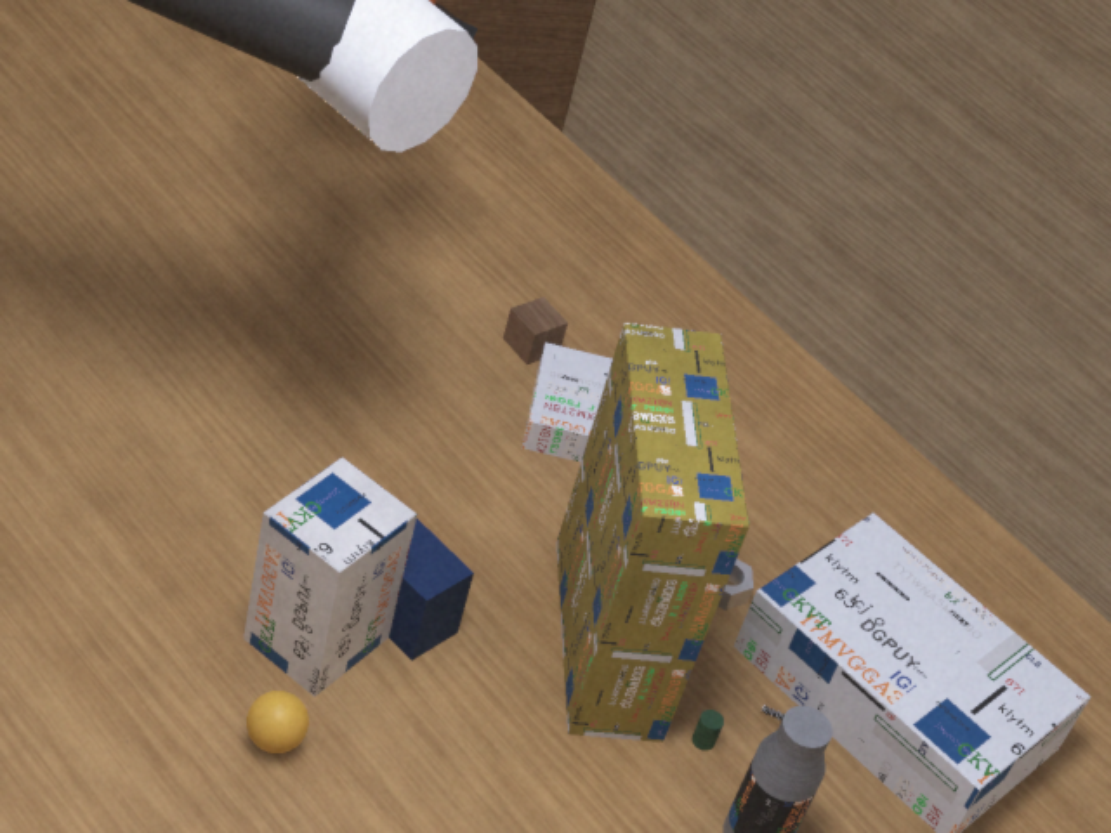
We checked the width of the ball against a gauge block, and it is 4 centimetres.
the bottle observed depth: 137 centimetres
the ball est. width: 4 centimetres
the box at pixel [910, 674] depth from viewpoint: 149 centimetres
